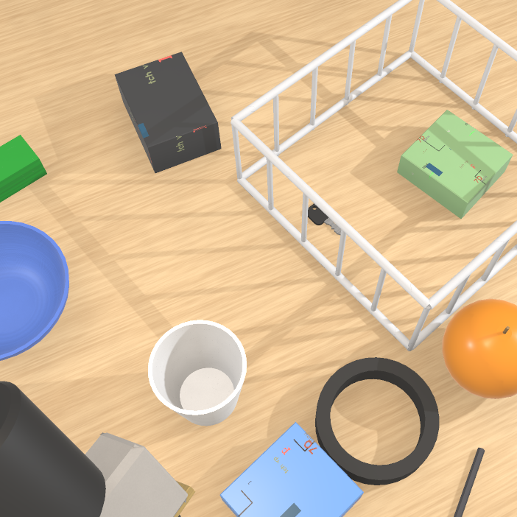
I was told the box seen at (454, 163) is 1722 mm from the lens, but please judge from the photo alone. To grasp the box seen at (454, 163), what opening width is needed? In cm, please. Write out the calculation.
Distance from the camera ≈ 70.0 cm
Endpoints: (419, 137), (488, 188)
Size in pixels = √((488 - 419)² + (188 - 137)²) = 86 px
Focal length ≈ 750 px
Actual size = distance from the camera × size in pixels / focal length = 70.0 × 86 / 750 = 8.0 cm
